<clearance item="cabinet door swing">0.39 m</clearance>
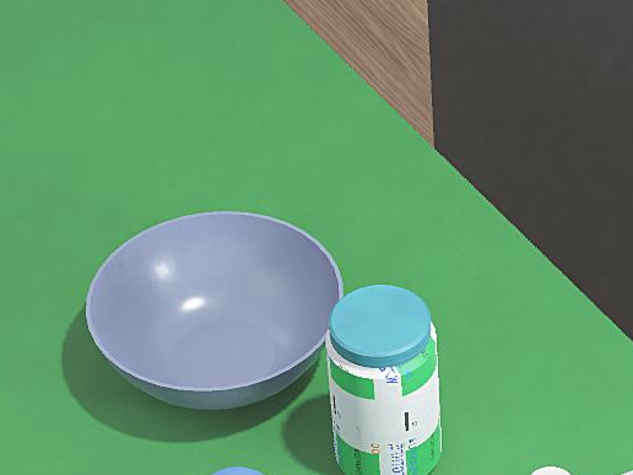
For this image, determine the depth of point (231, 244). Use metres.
Approx. 2.17 m

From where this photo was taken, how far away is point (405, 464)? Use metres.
Approx. 2.02 m

